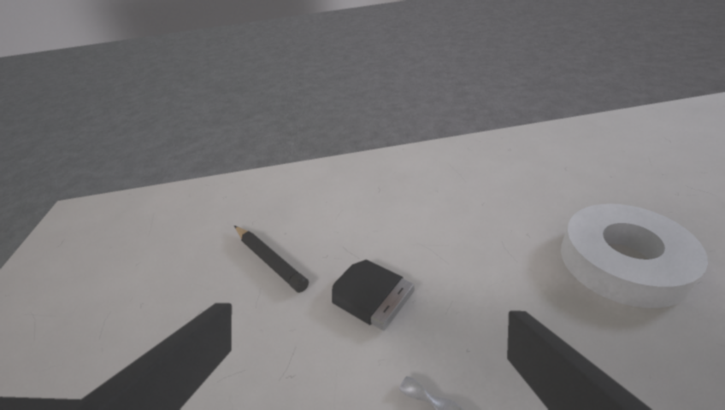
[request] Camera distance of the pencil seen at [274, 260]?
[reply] 25.5 cm
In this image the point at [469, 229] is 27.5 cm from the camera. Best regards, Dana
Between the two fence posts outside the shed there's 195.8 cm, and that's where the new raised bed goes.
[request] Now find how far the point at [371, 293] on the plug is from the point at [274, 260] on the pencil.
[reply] 7.5 cm
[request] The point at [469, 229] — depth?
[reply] 27.5 cm
